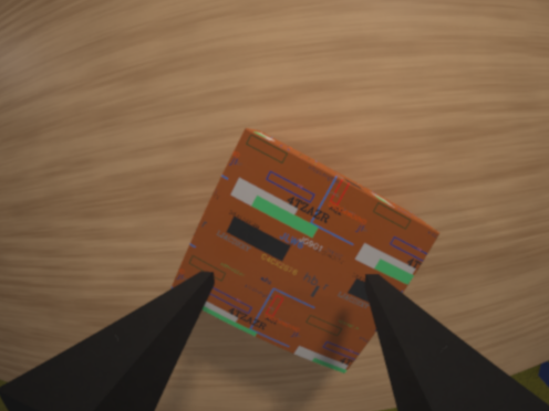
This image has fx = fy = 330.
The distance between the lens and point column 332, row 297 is 18 cm.
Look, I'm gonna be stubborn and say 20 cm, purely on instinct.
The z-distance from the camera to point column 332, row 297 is 18 cm.
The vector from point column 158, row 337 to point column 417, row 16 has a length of 24 cm.
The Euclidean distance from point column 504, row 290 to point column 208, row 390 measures 27 cm.
